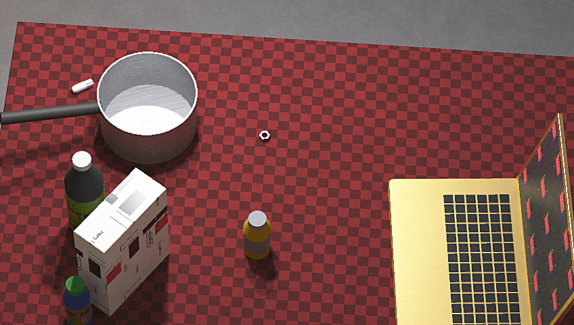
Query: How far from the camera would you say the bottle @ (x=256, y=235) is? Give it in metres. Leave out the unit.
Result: 3.47
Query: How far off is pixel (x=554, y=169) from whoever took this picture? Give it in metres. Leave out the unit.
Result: 3.43
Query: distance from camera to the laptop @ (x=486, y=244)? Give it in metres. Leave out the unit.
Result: 3.54
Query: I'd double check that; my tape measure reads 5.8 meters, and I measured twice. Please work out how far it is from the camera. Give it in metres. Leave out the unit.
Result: 5.8
